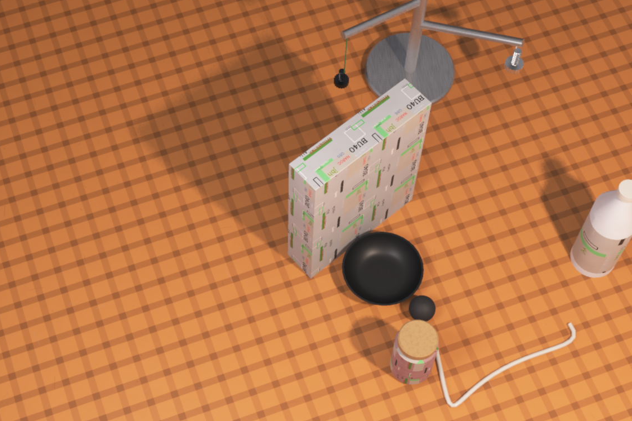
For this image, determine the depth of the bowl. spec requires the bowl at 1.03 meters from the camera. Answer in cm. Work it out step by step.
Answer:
Real size ≈ 12.2 cm
Edge pixels: (342, 268), (423, 268)
Size in the image = 423 − 342 = 81 px
Focal length ≈ 1180 px
Depth = focal length × real size / size in the image = 1180 × 12.2 / 81 = 177.7 cm
